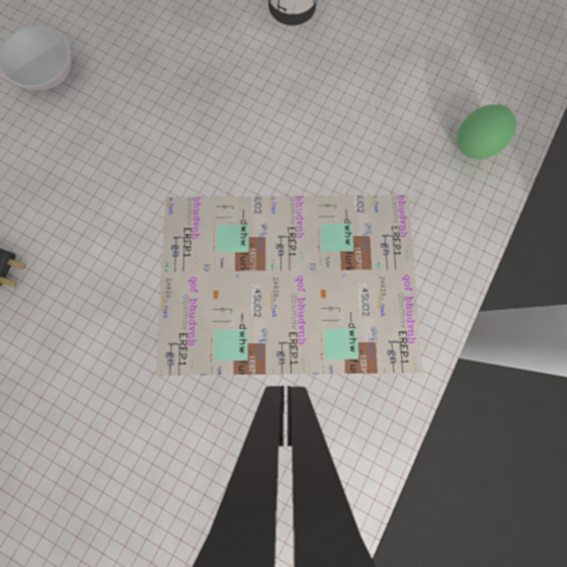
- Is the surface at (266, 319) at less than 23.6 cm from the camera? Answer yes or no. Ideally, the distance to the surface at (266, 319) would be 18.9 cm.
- no
